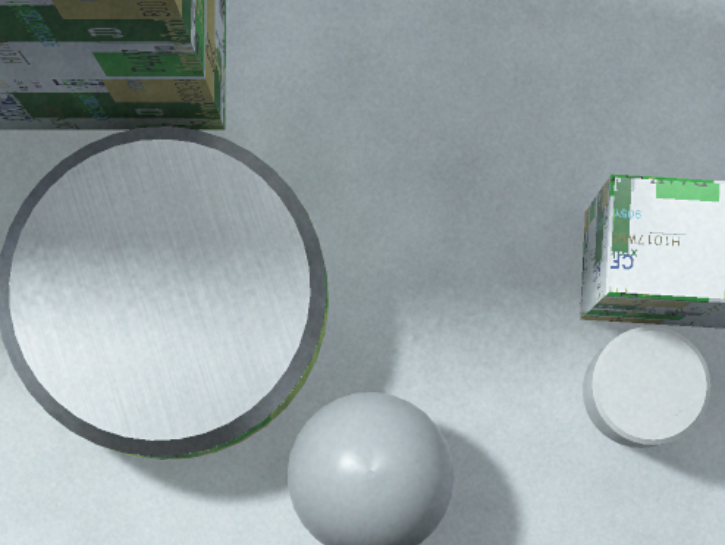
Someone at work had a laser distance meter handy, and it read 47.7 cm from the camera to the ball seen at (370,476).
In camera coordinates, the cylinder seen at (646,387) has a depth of 48.9 cm.
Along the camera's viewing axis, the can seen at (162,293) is 48.8 cm out.
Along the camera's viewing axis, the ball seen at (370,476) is 47.7 cm out.
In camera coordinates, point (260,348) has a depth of 48.6 cm.
